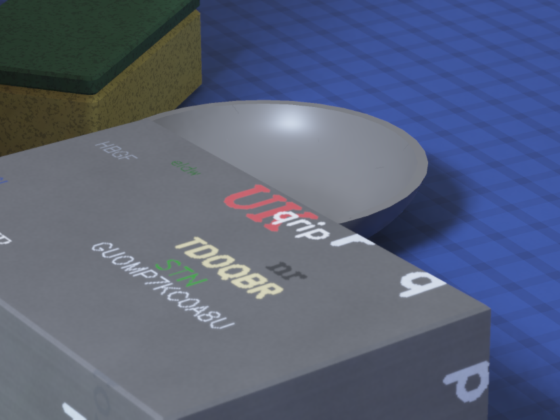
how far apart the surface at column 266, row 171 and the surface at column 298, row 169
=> 10 millimetres
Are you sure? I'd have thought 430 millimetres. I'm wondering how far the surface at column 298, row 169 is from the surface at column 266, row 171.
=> 10 millimetres
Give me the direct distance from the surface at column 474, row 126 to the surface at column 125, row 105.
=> 113 millimetres
